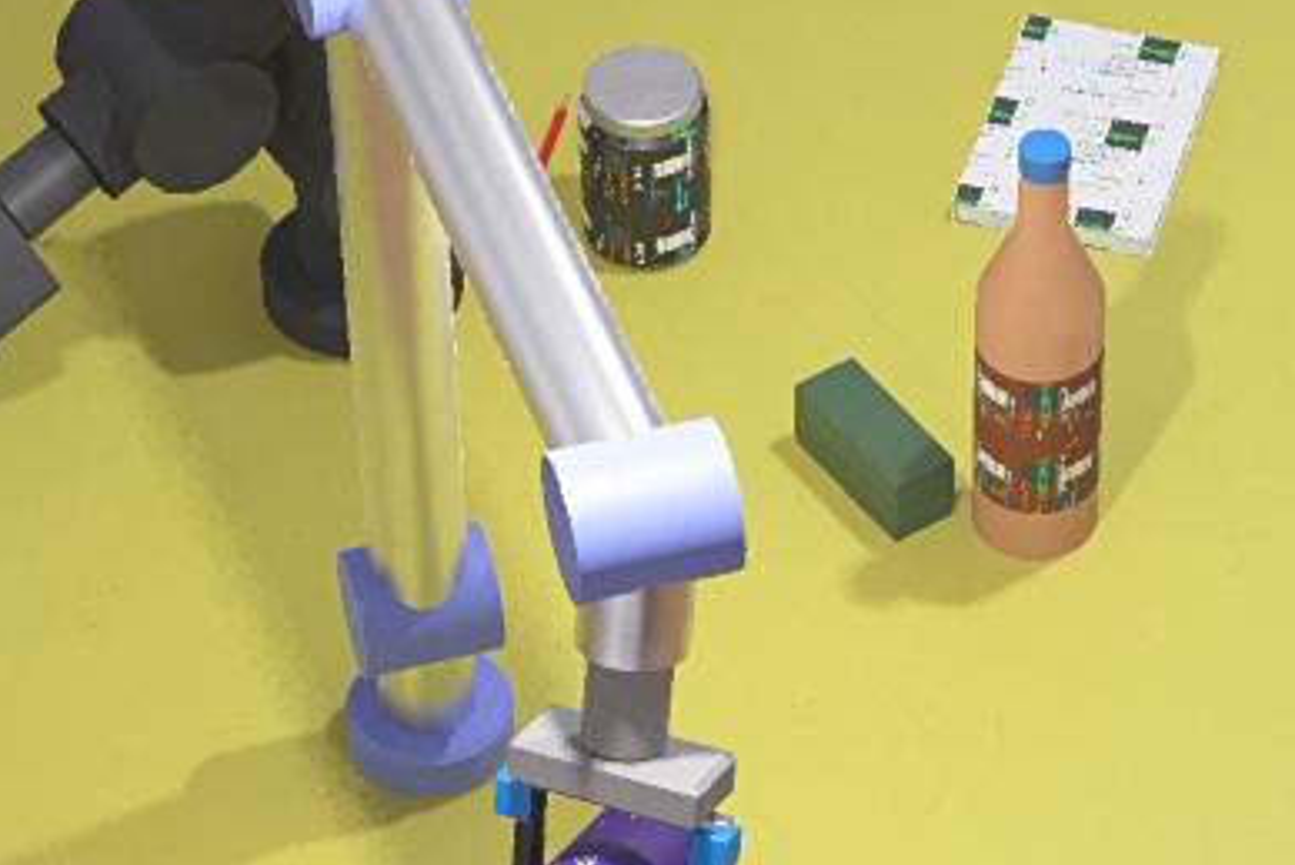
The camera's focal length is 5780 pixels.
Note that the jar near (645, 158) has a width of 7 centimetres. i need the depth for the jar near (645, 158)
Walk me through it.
Physical size = 7.0 cm, as given
Edge pixels: (583, 160), (710, 154)
Apparent size = √((710 - 583)² + (160 - 154)²) = 127 px
Distance = focal length × physical size / apparent size = 5780 × 7.0 / 127 = 318.6 cm
